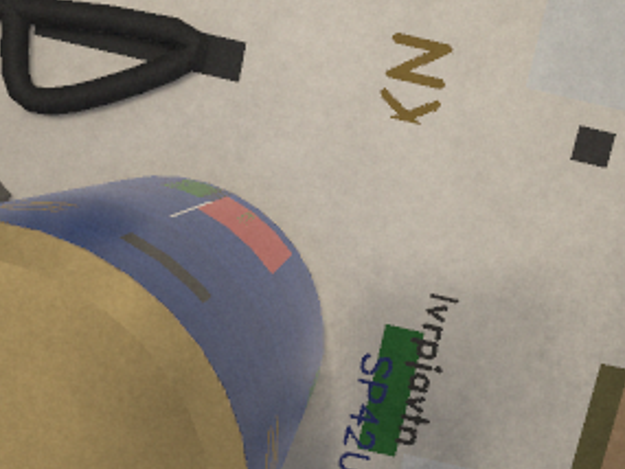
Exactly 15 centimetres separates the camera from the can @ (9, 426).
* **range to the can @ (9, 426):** 15 centimetres
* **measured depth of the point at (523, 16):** 26 centimetres
